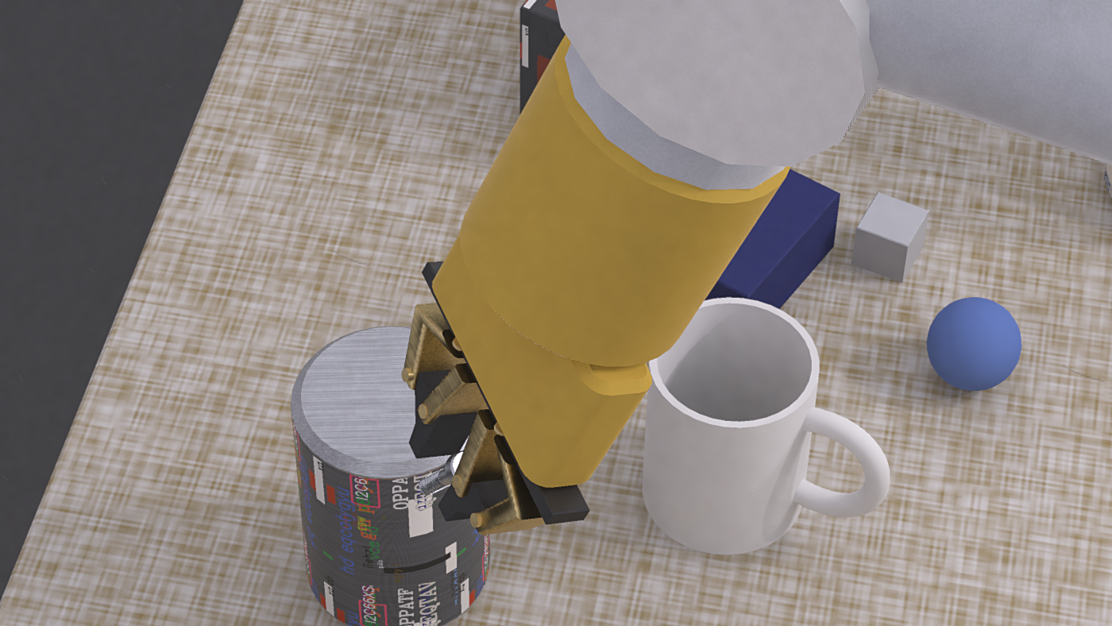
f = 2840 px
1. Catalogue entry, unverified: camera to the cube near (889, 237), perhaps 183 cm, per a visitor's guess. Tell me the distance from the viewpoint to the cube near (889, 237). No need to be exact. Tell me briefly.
Close to 124 cm.
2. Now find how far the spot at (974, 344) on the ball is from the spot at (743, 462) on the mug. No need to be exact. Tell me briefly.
It comes to 13 cm.
